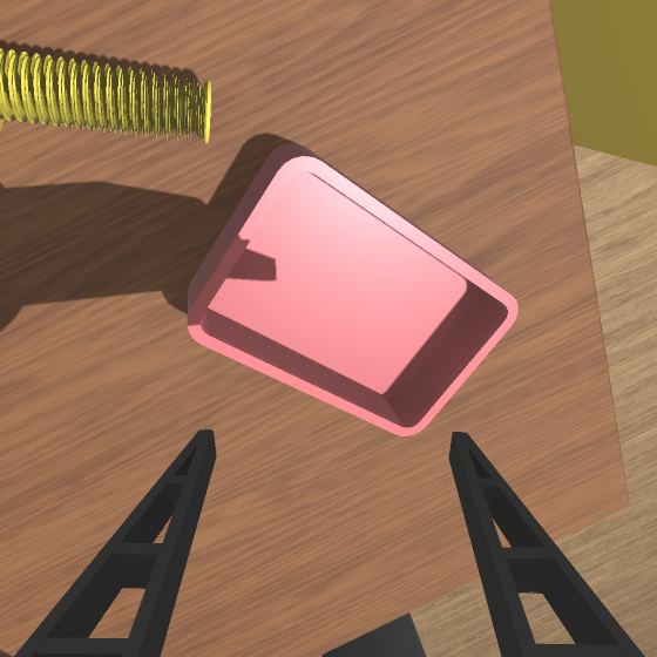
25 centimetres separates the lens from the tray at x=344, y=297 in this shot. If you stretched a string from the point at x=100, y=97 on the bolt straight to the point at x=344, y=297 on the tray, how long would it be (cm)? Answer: 12.8 centimetres.
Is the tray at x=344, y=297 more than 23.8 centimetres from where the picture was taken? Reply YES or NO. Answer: YES.
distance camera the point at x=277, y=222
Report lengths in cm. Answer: 22.6 centimetres.
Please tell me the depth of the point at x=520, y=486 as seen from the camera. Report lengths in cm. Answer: 34.7 centimetres.
